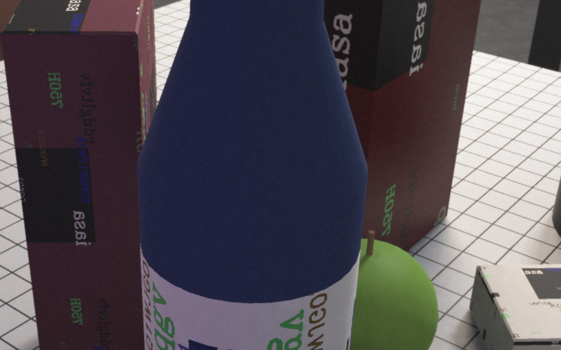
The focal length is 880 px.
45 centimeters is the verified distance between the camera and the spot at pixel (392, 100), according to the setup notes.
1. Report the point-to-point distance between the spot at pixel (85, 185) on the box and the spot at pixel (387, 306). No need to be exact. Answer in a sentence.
Measured in 3D, the distance from the spot at pixel (85, 185) on the box to the spot at pixel (387, 306) is 15 centimeters.
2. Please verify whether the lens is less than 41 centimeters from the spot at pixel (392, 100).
Nope.
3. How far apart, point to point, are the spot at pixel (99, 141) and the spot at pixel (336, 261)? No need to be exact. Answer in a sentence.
As the crow flies, the spot at pixel (99, 141) to the spot at pixel (336, 261) is 10 centimeters.
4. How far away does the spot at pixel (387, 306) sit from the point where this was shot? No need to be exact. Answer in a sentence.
The camera is separated from the spot at pixel (387, 306) by 39 centimeters.
